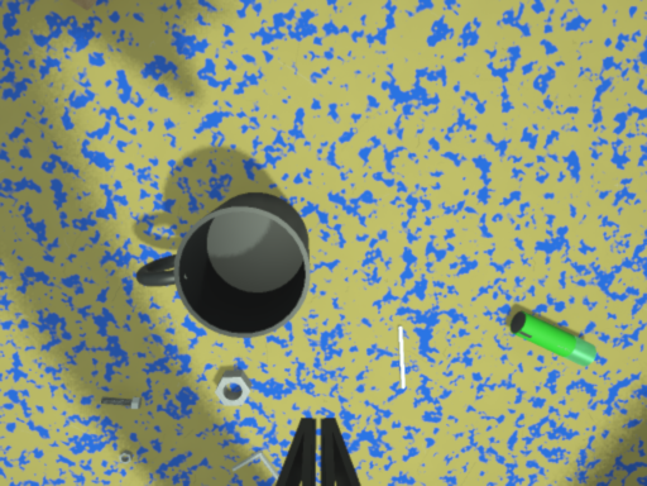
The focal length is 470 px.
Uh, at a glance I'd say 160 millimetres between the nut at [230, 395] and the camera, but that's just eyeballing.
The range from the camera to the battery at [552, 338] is 391 millimetres.
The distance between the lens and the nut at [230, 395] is 406 millimetres.
